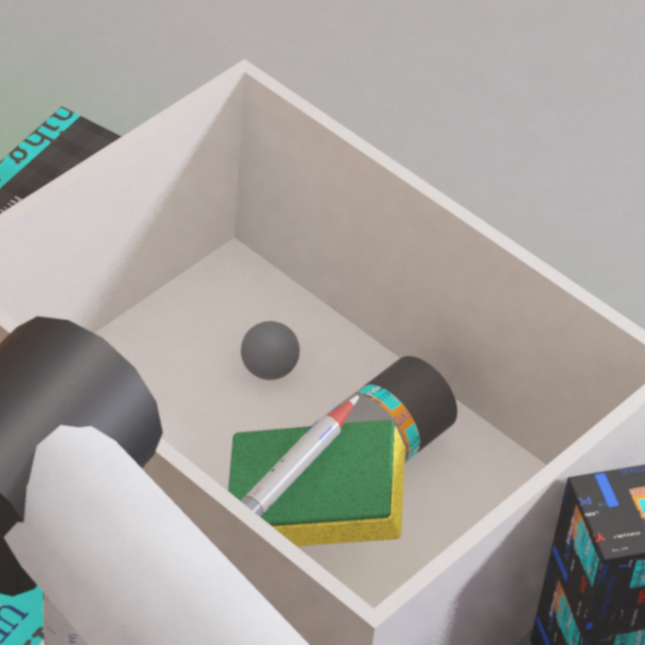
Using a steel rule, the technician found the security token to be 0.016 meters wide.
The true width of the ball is 0.04 meters.
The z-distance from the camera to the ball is 1.69 meters.
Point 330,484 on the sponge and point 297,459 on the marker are 0.03 meters apart.
